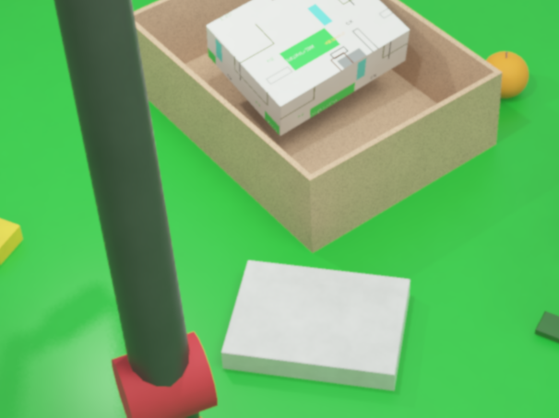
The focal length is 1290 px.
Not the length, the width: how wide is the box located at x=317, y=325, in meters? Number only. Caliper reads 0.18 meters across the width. 0.18
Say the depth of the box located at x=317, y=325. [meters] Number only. 1.35
